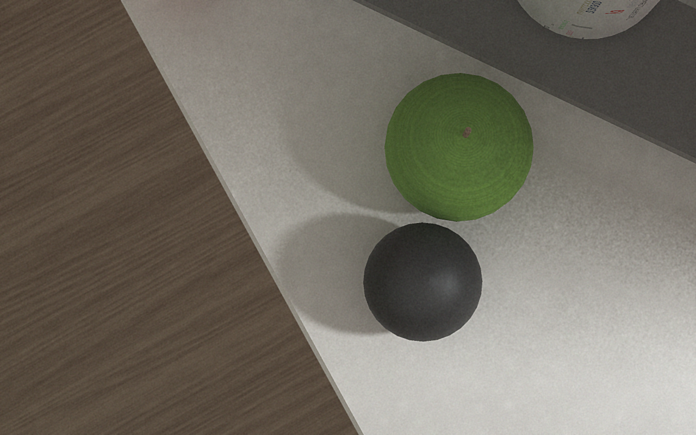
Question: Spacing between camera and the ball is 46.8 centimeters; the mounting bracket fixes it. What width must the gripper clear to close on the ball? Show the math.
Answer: Depth: about 46.8 cm (given)
Endpoints: (380, 240), (464, 324)
Apparent span = sqrt((464 - 380)^2 + (324 - 240)^2) = 119 px
Focal length: about 1140 px
Physical span = depth * apparent span / focal length = 46.8 * 119 / 1140 = 4.9 cm
